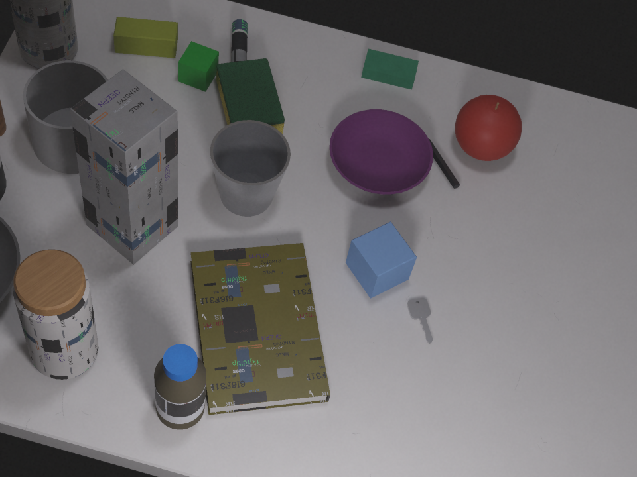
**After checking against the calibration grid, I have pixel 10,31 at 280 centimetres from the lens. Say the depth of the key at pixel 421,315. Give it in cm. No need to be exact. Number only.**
128

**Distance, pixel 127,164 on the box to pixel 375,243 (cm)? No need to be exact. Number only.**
32

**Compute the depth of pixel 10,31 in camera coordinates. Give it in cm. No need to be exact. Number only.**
280

